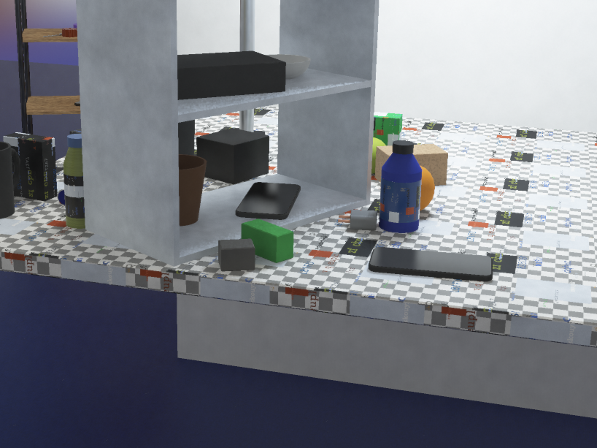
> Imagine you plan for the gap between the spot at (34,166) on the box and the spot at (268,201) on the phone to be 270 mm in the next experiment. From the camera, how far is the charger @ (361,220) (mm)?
1384
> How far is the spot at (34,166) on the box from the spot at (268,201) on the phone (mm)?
357
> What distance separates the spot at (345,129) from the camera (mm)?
1500
